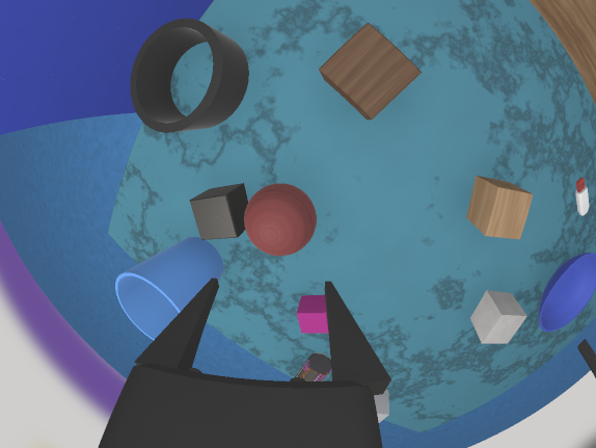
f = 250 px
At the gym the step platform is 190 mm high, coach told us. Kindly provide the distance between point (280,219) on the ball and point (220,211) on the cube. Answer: ~57 mm
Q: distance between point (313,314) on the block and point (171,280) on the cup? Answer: ~131 mm
